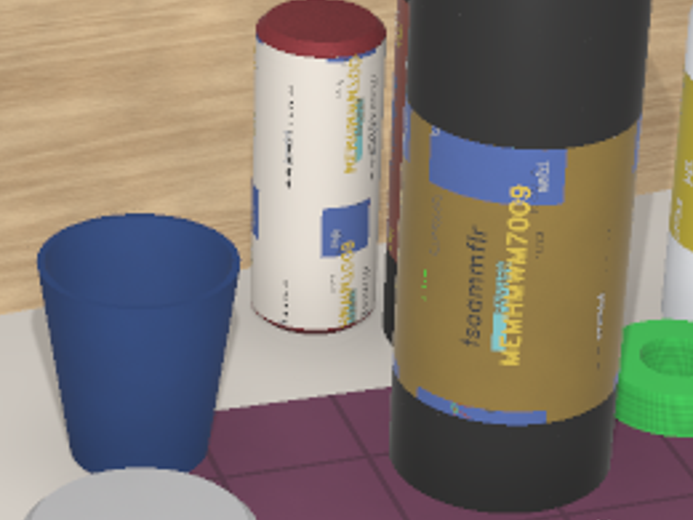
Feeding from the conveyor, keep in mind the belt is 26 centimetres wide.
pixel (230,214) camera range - 157.6 centimetres
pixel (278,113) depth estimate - 120.1 centimetres
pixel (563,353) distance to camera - 110.2 centimetres
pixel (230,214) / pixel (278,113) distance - 37.8 centimetres
